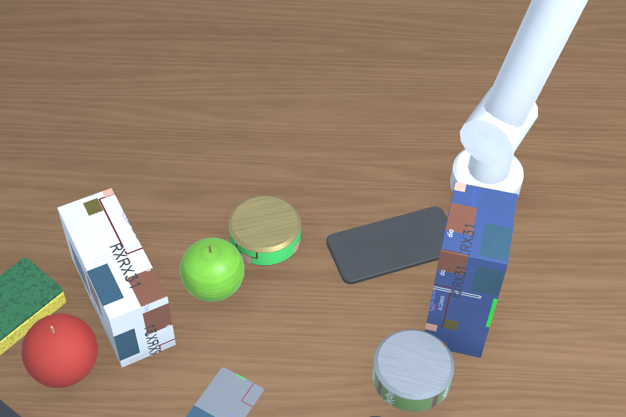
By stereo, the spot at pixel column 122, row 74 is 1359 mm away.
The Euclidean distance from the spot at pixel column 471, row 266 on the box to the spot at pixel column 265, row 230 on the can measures 280 mm.
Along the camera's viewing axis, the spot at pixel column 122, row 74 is 1359 mm out.
